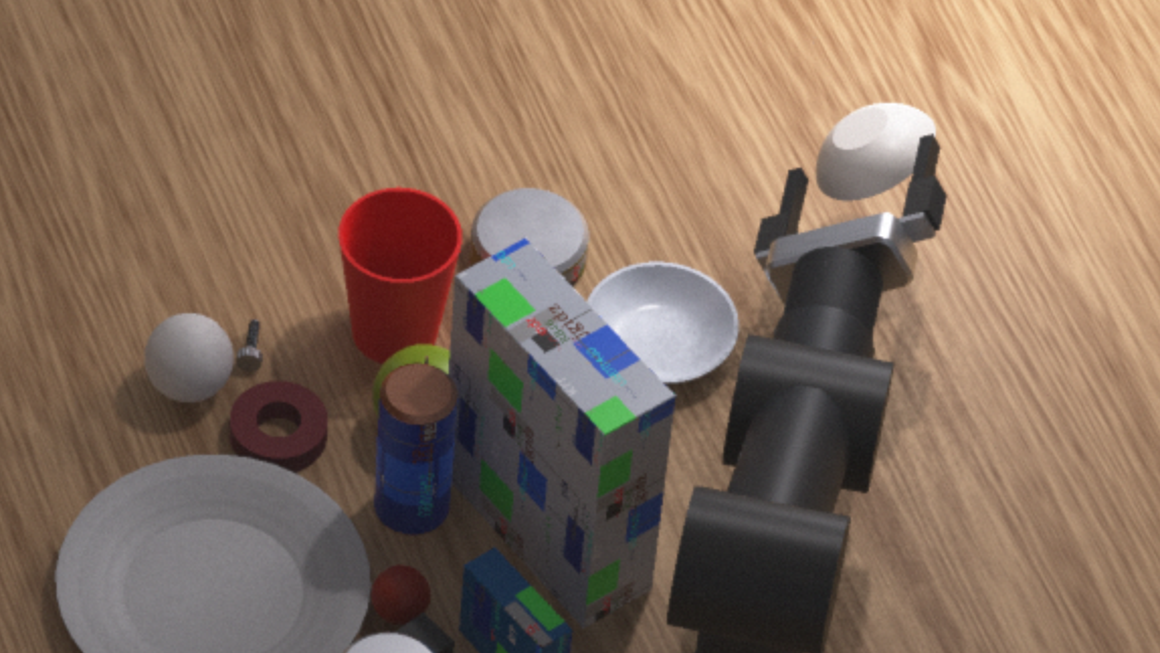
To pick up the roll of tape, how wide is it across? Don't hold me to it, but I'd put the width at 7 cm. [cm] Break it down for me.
Distance ≈ 380.3 cm
Edges: (231, 409), (326, 437)
Size in pixels = √((326 - 231)² + (437 - 409)²) = 99 px
Focal length ≈ 5400 px
Real size = distance × size in pixels / focal length = 380.3 × 99 / 5400 = 7.0 cm
